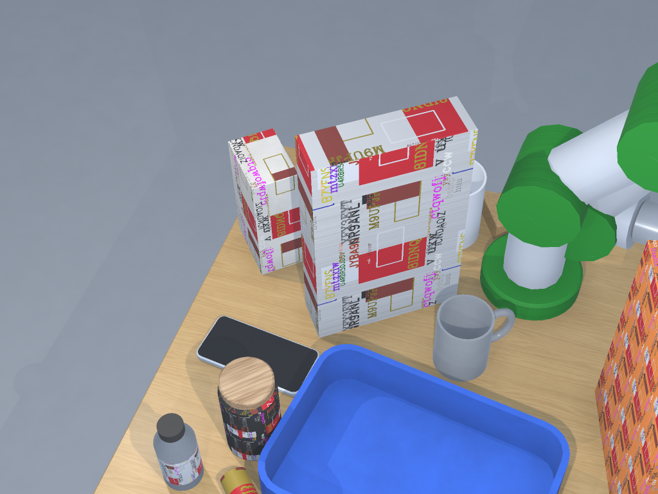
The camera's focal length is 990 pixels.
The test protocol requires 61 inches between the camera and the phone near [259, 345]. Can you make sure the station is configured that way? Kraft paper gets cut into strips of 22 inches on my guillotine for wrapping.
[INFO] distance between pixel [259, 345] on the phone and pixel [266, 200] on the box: 7 inches
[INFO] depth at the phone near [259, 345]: 51 inches
